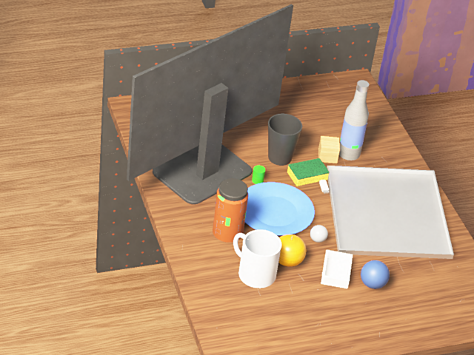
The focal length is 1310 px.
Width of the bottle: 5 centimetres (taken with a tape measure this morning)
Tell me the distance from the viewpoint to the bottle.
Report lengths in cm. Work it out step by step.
Physical span: about 5.0 cm (your figure)
Edge pixels: (344, 117), (366, 122)
Span in the image = sqrt((366 - 344)^2 + (122 - 117)^2) = 23 px
Distance = focal length * physical span / span in the image = 1310 * 5.0 / 23 = 284.8 cm
